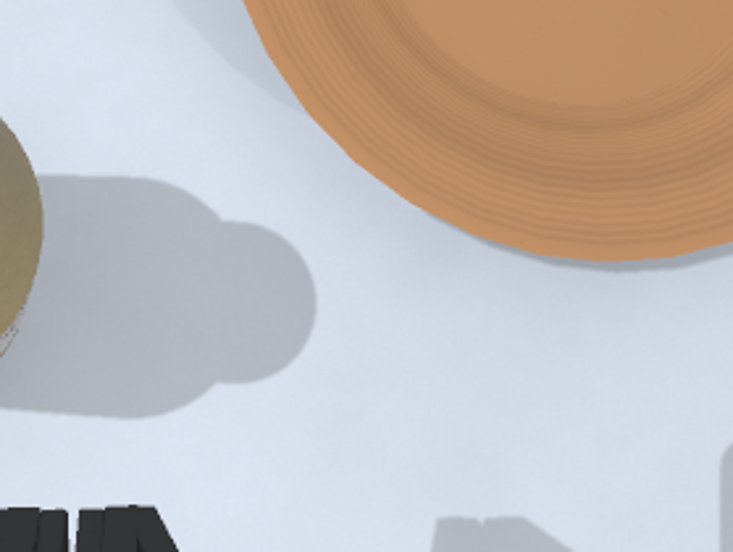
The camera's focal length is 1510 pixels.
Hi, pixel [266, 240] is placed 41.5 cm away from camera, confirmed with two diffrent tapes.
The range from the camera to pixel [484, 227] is 40.7 cm.
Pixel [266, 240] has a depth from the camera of 41.5 cm.
